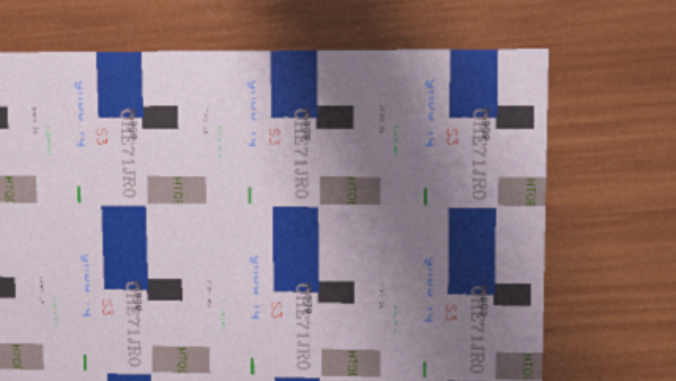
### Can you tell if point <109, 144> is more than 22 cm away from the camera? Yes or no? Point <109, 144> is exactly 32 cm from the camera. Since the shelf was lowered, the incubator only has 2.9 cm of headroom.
Yes

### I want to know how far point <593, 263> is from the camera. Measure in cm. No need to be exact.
That's 29 cm.

